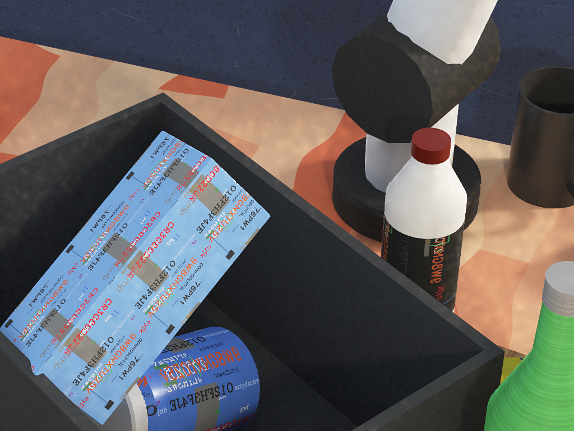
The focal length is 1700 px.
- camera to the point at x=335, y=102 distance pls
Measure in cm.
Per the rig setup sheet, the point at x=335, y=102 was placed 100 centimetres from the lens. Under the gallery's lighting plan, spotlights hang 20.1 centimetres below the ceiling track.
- 100 centimetres
